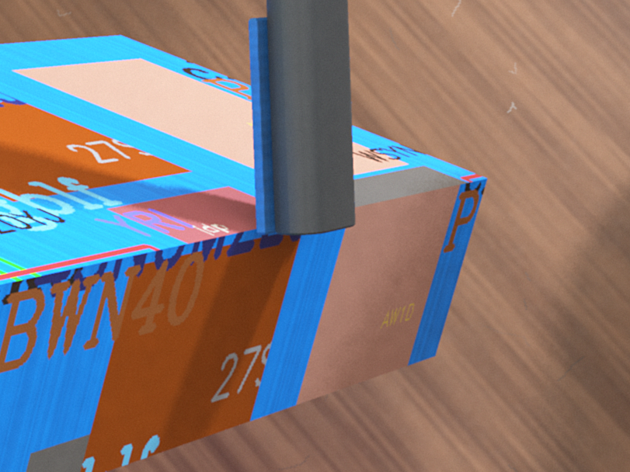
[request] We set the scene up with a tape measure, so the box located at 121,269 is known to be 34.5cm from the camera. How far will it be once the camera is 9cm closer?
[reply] 25.5cm.
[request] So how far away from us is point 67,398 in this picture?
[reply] 34.5cm.
